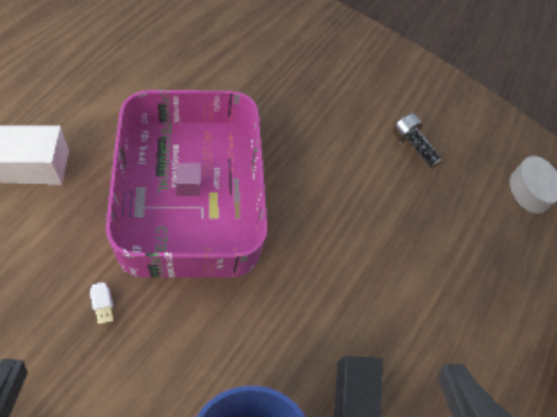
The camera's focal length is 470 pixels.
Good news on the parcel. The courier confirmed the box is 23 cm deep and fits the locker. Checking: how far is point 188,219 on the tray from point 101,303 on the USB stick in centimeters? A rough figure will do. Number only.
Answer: 10
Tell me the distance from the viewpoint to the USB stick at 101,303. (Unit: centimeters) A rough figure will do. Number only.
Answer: 34
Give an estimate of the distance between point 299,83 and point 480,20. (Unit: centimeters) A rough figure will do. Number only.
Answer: 184
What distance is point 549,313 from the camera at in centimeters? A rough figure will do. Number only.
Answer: 41
